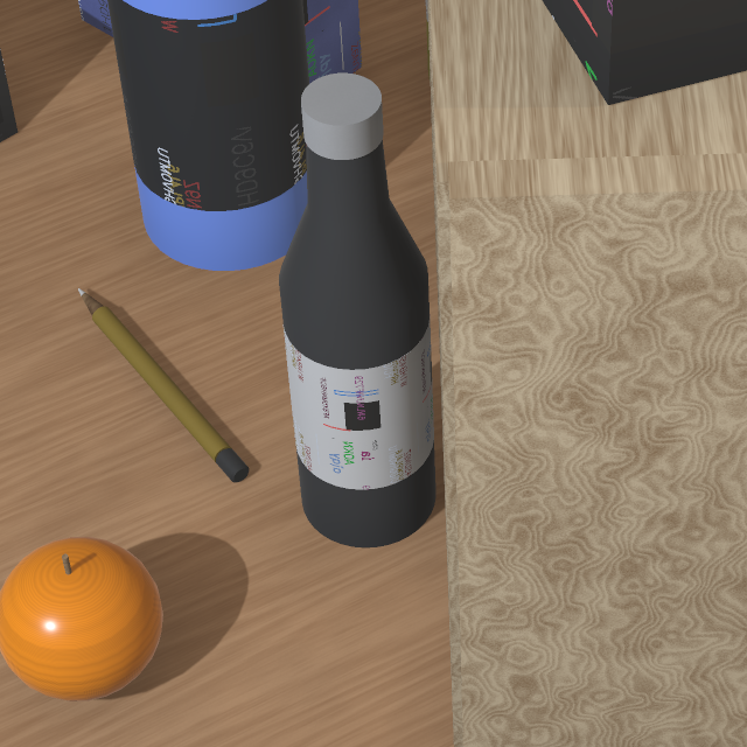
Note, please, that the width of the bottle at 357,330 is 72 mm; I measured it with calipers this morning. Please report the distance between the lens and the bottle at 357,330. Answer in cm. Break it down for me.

True span ~ 7.2 cm (your figure)
Endpoints: (283, 313), (428, 307)
Apparent span = sqrt((428 - 283)**2 + (313 - 307)**2) = 145 px
Focal length ~ 2250 px
Distance from the camera = focal length * true span / apparent span = 2250 * 7.2 / 145 = 111.7 cm
